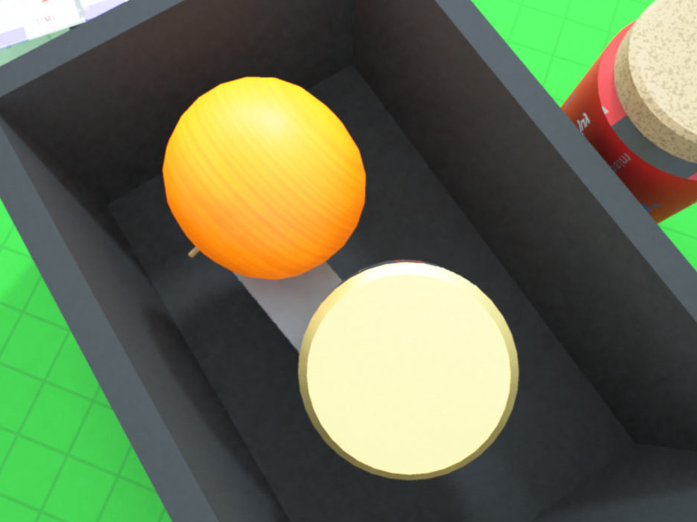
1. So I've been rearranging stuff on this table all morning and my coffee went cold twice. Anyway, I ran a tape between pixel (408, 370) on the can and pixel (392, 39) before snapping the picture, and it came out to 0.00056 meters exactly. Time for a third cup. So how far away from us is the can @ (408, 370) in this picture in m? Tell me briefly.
Roughly 0.214 meters.
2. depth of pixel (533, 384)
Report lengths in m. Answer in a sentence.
Its depth is about 0.31 meters.
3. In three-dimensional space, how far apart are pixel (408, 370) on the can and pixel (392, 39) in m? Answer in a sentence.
I think there's been a mix-up: it looks like 0.172 meters, not 0.00056 meters.
